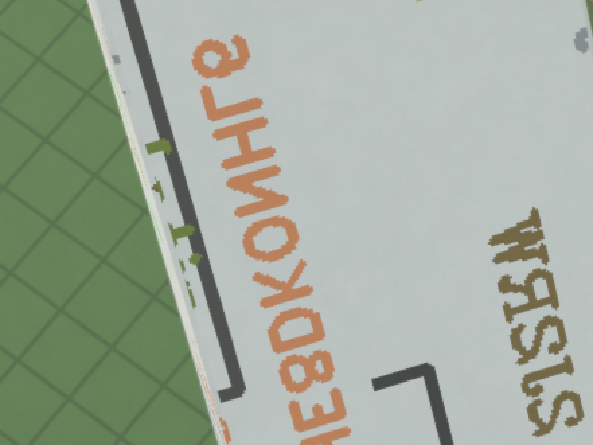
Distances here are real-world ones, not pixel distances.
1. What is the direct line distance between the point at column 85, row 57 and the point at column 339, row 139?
Roughly 1291 millimetres.
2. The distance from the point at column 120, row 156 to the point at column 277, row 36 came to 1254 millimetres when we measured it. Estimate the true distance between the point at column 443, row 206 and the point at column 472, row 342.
Straight line: 20 millimetres.
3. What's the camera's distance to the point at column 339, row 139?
266 millimetres from the camera.
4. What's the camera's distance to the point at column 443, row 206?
It's 270 millimetres away.
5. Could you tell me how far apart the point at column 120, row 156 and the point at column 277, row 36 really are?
I'll go with the given 1254 millimetres.
